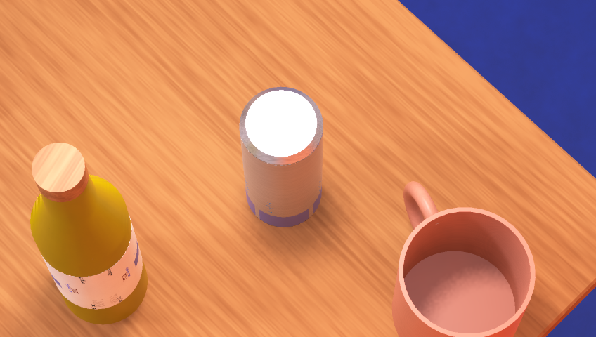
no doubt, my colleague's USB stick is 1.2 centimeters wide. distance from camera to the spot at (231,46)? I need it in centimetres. 123.5
